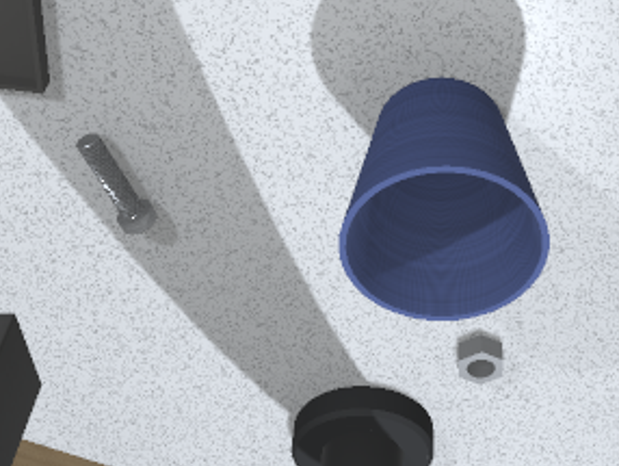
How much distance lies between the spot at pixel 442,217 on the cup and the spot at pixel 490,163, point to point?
roughly 86 millimeters
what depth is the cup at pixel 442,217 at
roughly 447 millimeters
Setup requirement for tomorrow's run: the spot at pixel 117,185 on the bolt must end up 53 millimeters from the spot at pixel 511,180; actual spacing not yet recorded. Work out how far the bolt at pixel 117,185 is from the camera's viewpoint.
roughly 471 millimeters
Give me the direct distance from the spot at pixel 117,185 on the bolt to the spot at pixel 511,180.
roughly 204 millimeters
